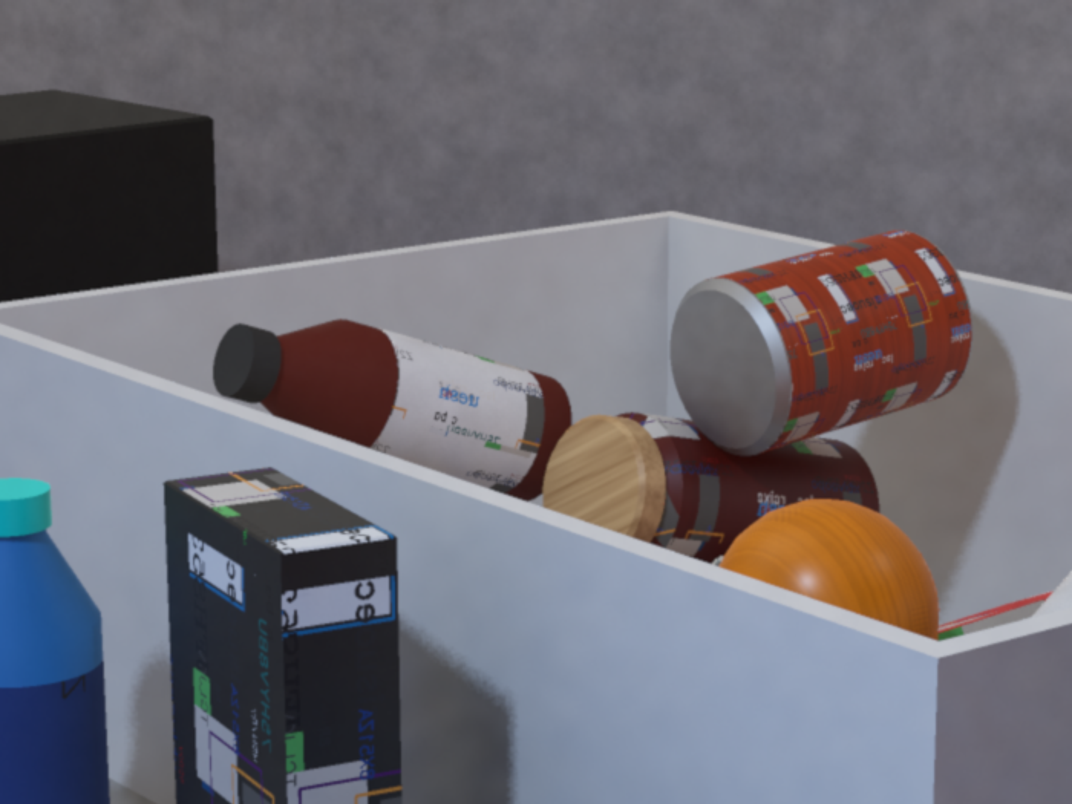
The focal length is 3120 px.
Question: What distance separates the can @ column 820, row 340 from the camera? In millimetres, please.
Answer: approx. 1249 mm

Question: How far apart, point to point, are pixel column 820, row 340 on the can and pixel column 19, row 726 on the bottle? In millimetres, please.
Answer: approx. 370 mm

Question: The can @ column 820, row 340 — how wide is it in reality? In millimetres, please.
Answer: approx. 72 mm

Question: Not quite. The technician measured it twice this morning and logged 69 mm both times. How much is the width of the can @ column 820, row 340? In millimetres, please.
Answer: 69 mm

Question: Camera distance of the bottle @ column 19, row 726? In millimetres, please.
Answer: approx. 1024 mm

